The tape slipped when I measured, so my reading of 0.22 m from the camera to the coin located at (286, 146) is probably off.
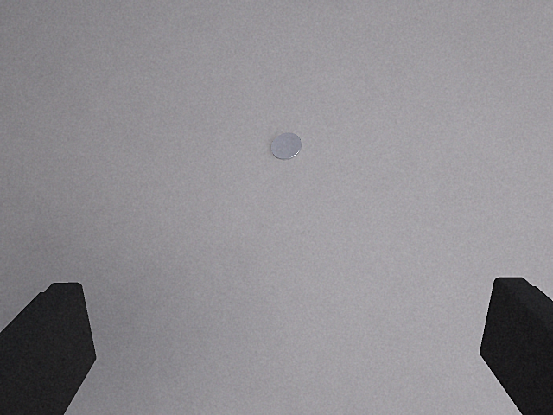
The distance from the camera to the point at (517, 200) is 0.236 m.
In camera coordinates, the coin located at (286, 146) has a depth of 0.291 m.
